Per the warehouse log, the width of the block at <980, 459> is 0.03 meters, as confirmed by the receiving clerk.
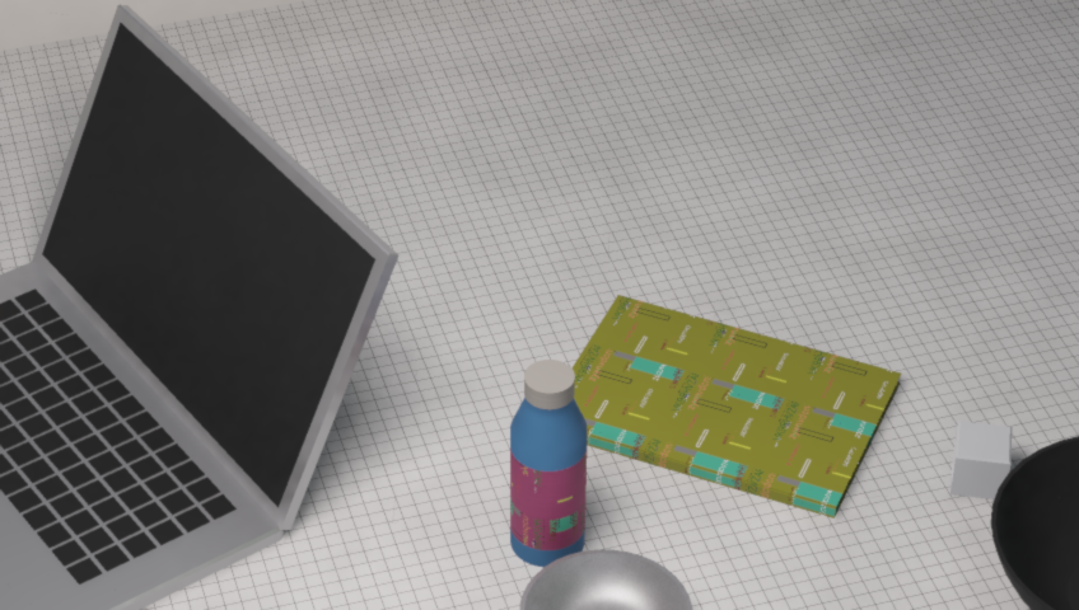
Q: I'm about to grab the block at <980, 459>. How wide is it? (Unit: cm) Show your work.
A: Physical span = 3.0 cm (as stated)
So the width is 3.0 cm.
